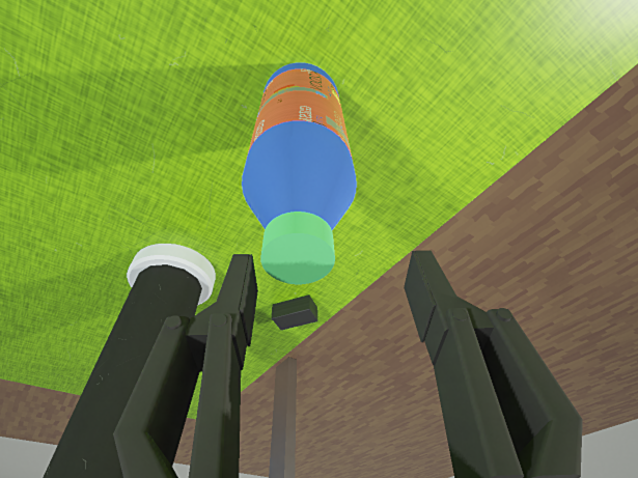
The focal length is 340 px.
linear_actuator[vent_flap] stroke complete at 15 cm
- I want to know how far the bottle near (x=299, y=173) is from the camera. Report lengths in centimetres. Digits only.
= 14.8
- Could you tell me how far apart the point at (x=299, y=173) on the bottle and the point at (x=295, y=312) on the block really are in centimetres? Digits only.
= 28.8
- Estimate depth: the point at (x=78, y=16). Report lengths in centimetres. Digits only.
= 21.7
